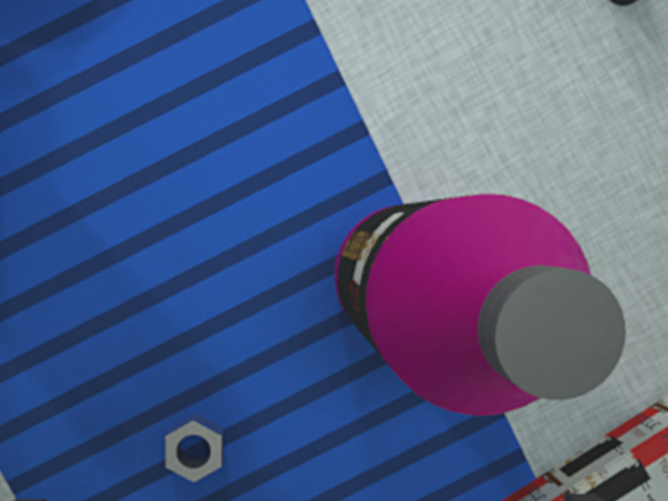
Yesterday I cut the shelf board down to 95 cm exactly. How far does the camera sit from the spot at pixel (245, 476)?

Around 33 cm.

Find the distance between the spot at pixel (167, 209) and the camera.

Around 32.2 cm.

